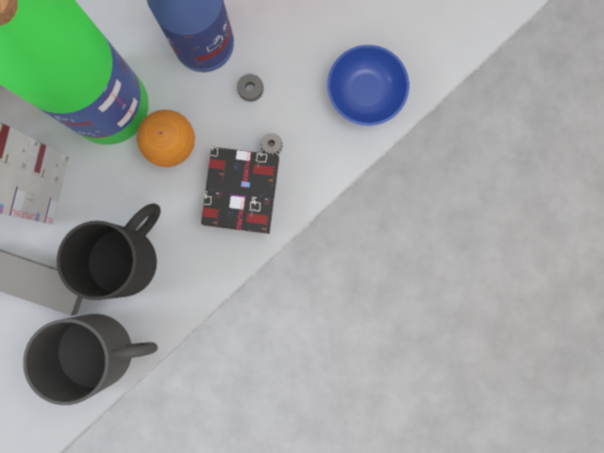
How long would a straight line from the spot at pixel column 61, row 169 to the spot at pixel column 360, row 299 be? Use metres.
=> Close to 0.85 meters.
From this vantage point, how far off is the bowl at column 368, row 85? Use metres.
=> Roughly 0.8 meters.
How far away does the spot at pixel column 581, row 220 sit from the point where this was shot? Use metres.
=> 1.53 meters.
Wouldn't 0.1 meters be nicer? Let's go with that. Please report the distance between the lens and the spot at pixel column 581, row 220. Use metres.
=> Its depth is about 1.53 meters.
